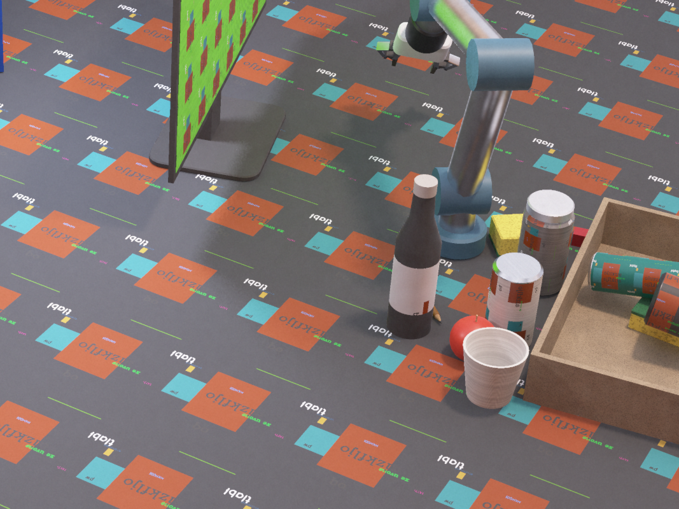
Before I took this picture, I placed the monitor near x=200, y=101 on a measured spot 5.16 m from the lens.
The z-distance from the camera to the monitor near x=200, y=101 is 5.16 m.
